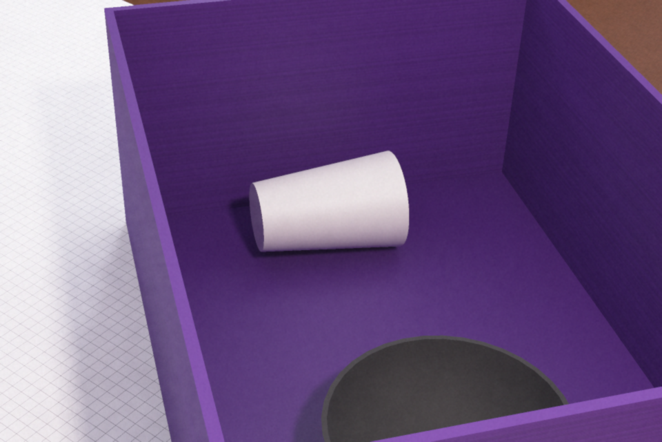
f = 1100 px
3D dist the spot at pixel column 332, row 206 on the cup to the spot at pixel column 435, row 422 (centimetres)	16.9
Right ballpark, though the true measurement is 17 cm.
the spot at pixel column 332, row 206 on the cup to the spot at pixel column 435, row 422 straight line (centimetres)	17
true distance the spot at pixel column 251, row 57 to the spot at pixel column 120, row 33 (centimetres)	9.1
